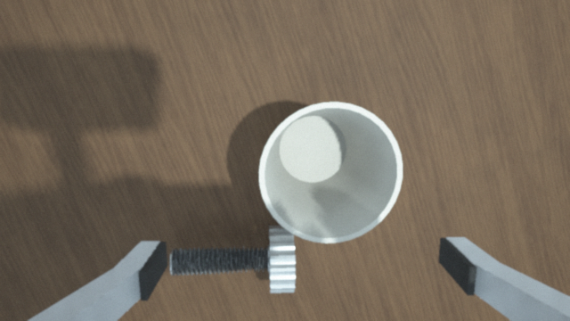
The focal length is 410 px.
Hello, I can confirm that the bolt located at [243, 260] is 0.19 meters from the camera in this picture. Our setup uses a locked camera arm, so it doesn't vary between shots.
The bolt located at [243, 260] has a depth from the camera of 0.19 meters.
